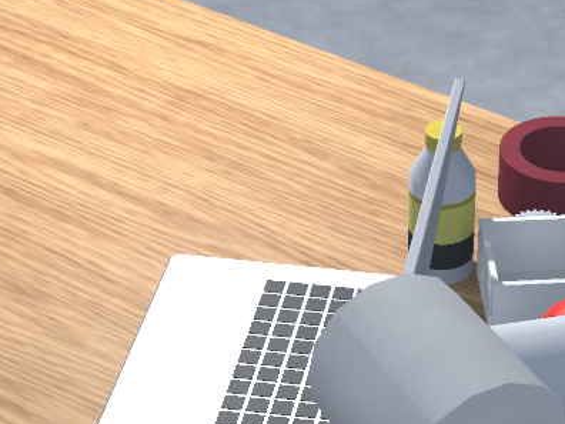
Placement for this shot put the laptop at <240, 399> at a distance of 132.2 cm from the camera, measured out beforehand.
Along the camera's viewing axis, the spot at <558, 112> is 283.7 cm out.
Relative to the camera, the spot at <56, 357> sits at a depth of 138.4 cm.
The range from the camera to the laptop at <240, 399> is 132.2 cm.
